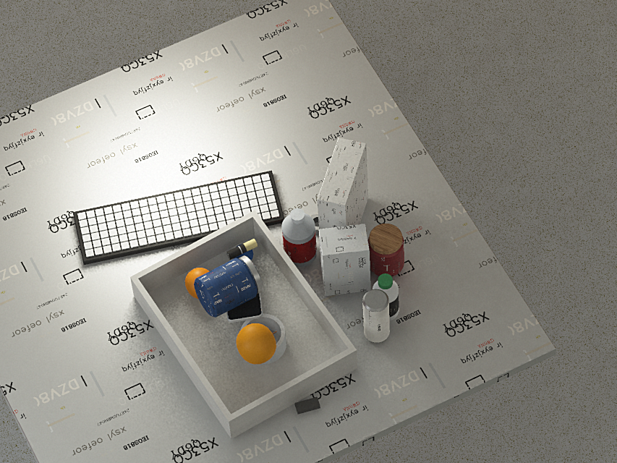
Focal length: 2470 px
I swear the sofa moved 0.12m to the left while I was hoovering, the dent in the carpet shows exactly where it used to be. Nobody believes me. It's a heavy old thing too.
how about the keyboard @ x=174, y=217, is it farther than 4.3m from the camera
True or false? true
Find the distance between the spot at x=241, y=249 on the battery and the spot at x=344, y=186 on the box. 0.27m
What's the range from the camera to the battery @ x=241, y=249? 5.14m
